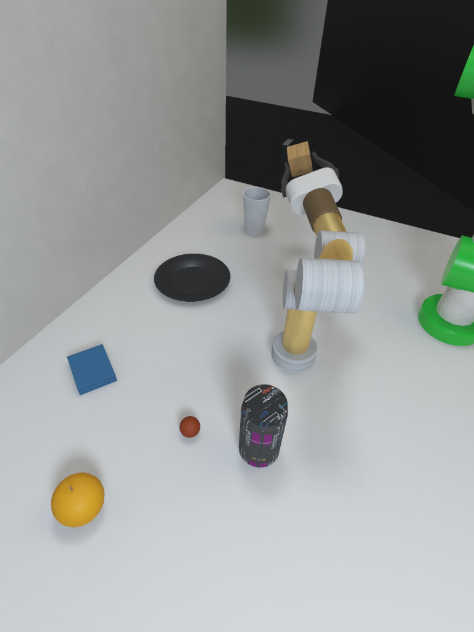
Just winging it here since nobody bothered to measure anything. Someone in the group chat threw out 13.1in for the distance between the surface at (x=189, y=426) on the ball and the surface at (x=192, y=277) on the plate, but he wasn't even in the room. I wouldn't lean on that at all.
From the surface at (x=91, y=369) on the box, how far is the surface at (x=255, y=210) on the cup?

21.7in.

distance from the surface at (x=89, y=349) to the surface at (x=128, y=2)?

25in.

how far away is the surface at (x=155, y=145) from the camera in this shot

35.6in.

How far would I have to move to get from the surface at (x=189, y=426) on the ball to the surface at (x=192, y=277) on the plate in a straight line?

15.8in.

